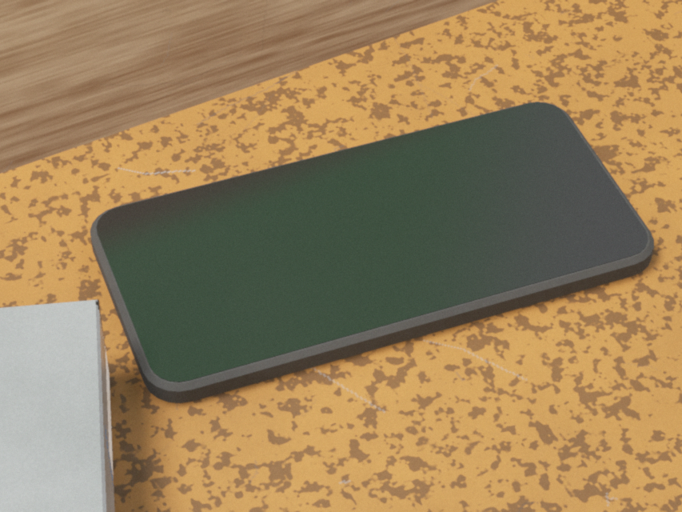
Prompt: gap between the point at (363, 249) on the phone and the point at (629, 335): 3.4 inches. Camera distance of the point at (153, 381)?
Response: ~20.2 inches

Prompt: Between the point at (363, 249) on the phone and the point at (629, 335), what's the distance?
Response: 3.4 inches

